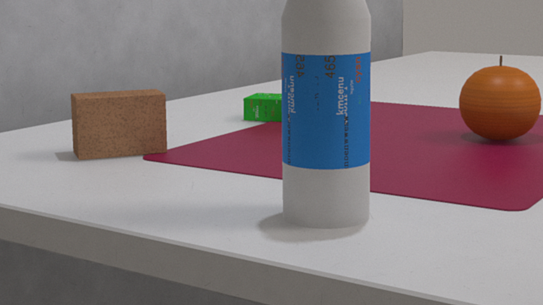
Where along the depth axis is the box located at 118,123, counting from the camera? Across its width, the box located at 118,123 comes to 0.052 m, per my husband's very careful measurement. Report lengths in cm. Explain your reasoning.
Real span = 5.2 cm (from the question)
Edge pixels: (117, 90), (121, 156)
Apparent span = sqrt((121 - 117)^2 + (156 - 90)^2) = 66 px
Focal length: about 890 px
Depth = focal length * real span / apparent span = 890 * 5.2 / 66 = 70.1 cm
